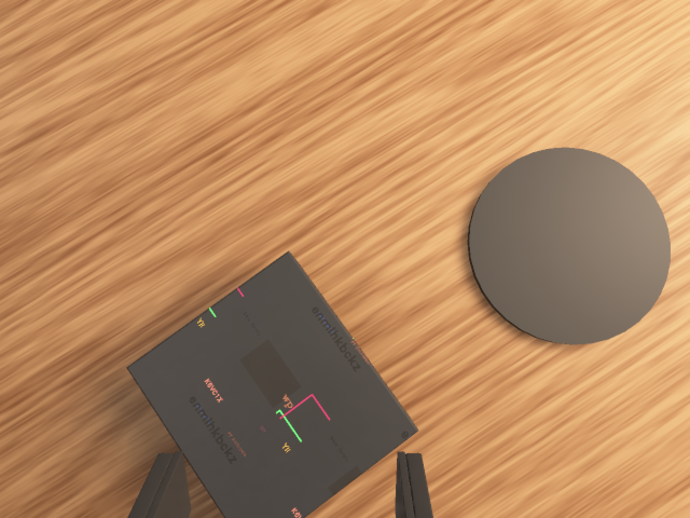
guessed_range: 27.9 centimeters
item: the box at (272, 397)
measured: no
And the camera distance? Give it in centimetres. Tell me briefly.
Depth: 20 centimeters.
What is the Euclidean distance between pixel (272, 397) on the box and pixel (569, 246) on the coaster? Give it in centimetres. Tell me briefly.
~15.3 centimeters
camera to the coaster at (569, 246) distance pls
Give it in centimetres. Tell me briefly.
Looks like 24 centimeters.
